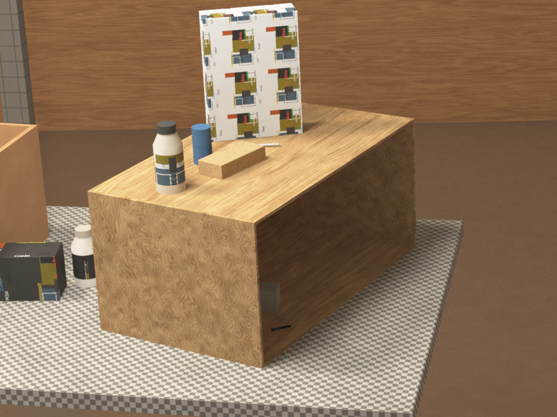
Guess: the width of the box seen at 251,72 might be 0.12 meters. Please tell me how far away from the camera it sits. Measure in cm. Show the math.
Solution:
Real size ≈ 16.2 cm
Edges: (203, 75), (299, 69)
Size in the image = √((299 - 203)² + (75 - 69)²) = 96 px
Focal length ≈ 1600 px
Depth = focal length · real size / size in the image = 1600 · 16.2 / 96 = 270.0 cm
